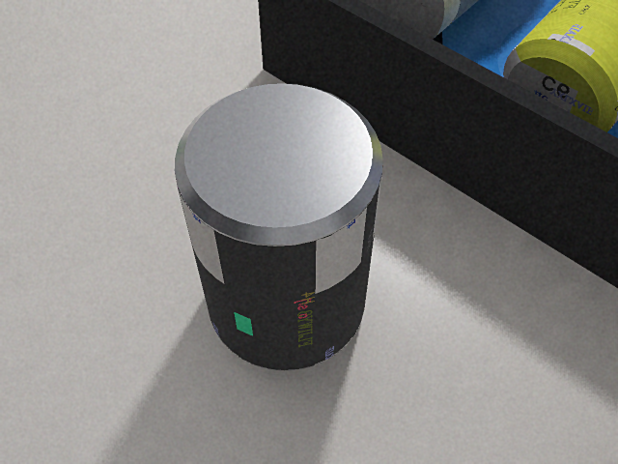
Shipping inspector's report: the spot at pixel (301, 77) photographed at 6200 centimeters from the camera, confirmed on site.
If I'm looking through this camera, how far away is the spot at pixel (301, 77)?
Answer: About 41 centimeters, going by the photo. Is 6200 centimeters a typo?
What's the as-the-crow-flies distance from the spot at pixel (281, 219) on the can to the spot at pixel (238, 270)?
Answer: Roughly 3 centimeters.
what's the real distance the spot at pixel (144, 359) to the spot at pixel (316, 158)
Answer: Roughly 13.7 centimeters.
